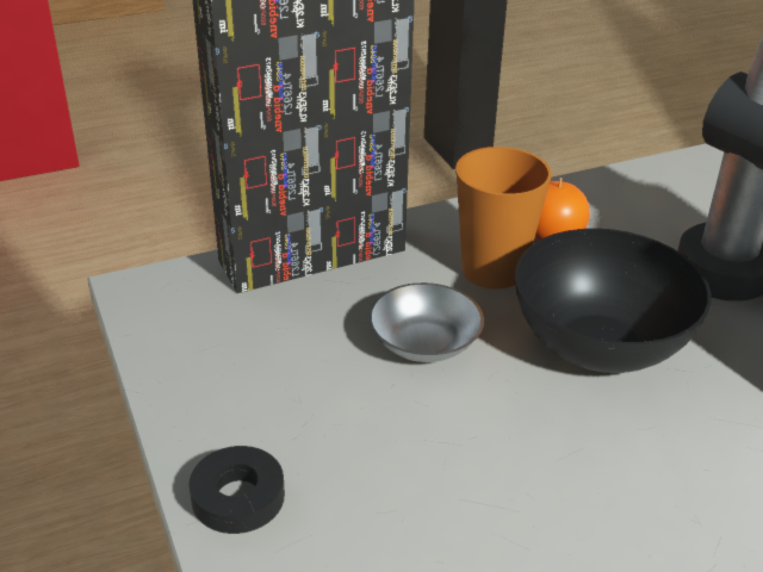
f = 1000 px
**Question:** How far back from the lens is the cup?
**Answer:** Roughly 90.8 centimetres.

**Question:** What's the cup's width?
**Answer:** Roughly 7.5 centimetres.

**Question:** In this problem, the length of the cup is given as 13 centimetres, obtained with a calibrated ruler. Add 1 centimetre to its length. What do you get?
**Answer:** 14 centimetres.

